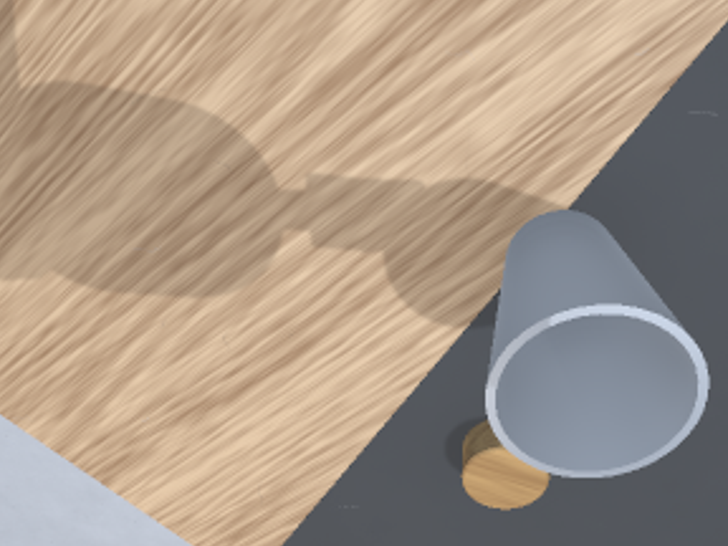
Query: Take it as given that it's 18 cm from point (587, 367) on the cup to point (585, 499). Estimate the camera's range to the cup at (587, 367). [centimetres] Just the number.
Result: 32.1
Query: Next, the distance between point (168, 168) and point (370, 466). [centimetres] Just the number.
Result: 24.4
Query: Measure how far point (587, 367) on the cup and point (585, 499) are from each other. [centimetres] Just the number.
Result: 18
